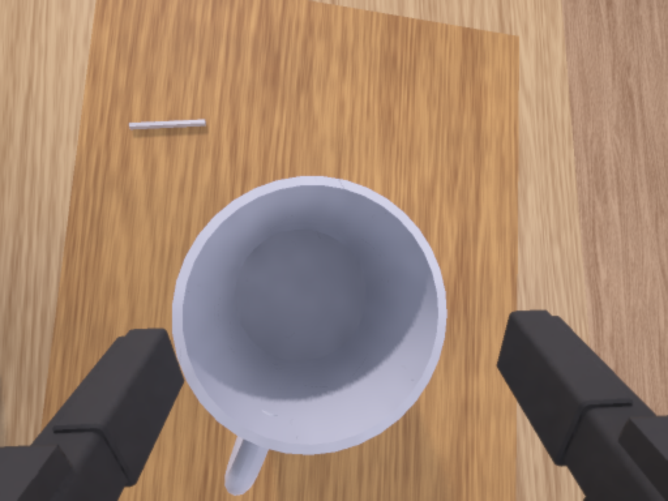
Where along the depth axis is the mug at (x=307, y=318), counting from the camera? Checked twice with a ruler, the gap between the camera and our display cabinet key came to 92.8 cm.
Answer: 20.7 cm
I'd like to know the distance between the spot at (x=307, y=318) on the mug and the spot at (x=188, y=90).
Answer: 16.4 cm
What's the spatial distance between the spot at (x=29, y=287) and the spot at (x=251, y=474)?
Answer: 17.5 cm
